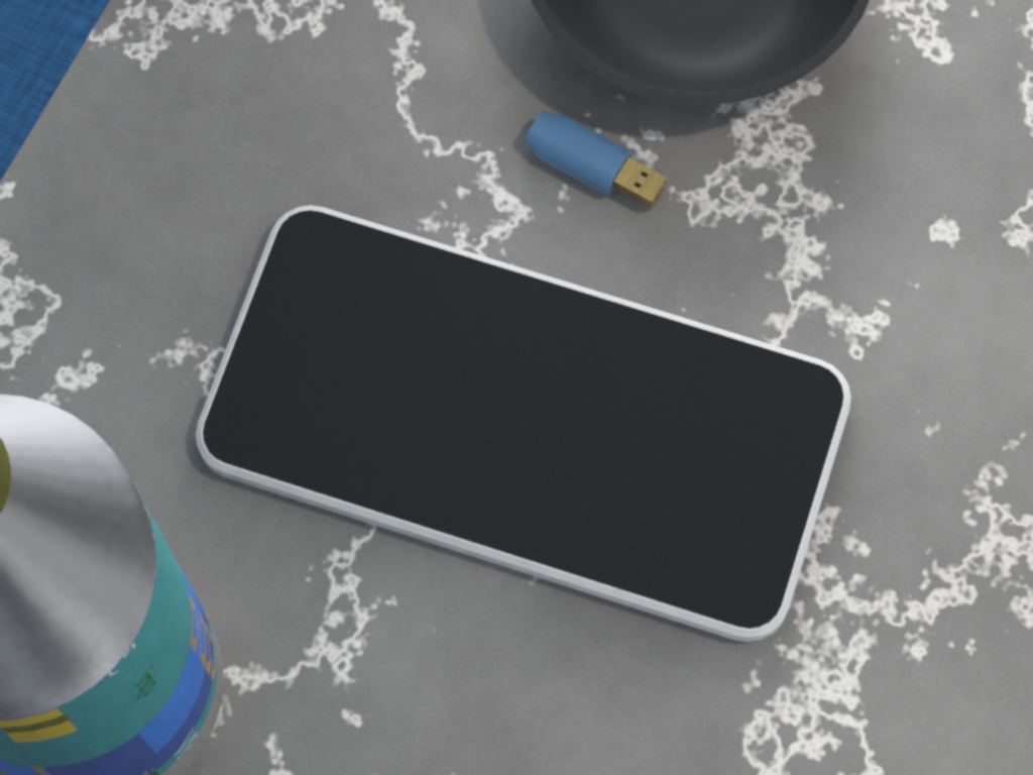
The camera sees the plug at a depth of 27.2 inches.
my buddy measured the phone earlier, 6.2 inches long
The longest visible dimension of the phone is 6.2 inches.
